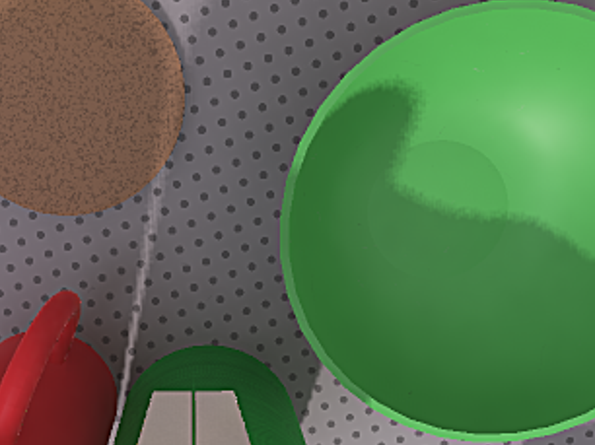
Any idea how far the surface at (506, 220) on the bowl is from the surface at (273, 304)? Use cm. 10.6cm
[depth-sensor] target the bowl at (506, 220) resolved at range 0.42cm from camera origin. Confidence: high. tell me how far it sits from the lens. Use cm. It looks closer to 24.5cm, so I'd double-check that 0.42cm.
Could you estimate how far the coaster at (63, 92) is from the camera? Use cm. 20cm
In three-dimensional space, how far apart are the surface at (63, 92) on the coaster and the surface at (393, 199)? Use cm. 14.7cm
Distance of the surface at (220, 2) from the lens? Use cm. 21cm
